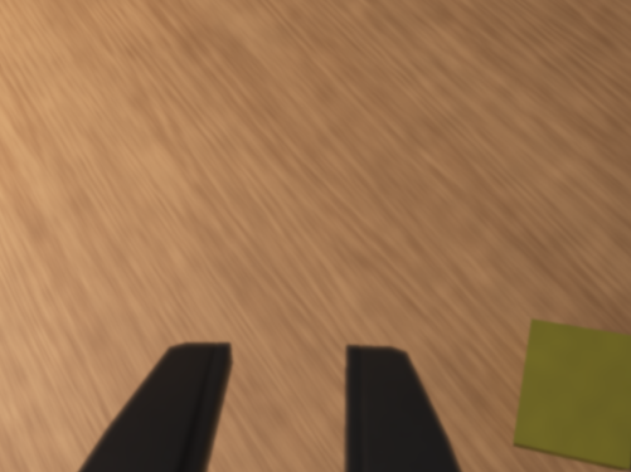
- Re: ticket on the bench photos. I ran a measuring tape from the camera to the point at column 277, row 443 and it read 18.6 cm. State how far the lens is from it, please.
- 18.6 cm.
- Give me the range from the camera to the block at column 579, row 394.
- ~15.4 cm.
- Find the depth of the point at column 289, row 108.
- ~22.8 cm.
